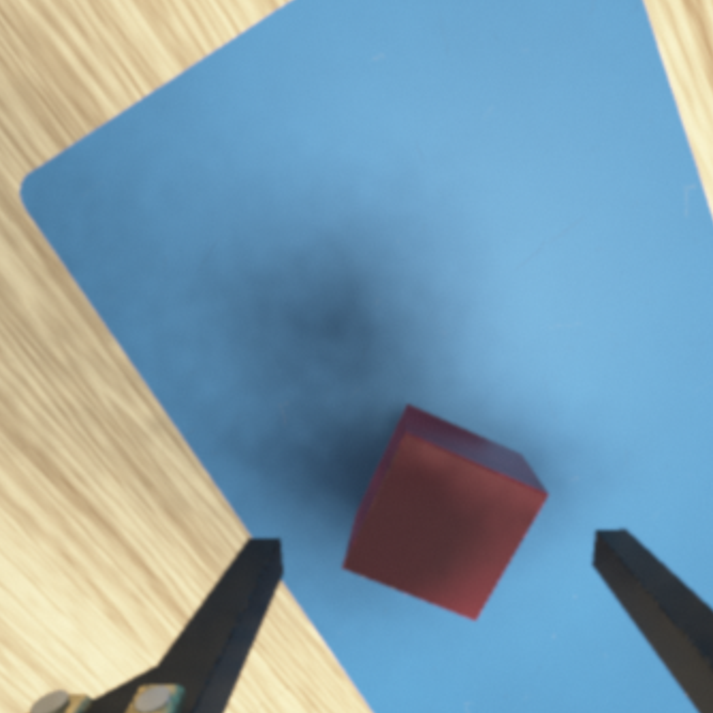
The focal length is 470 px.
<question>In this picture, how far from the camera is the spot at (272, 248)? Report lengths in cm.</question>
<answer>About 18.1cm</answer>
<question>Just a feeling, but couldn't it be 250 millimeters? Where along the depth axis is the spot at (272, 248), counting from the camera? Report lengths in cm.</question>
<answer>About 18.1cm</answer>
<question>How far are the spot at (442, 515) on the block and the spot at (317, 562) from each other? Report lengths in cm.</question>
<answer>About 7.9cm</answer>
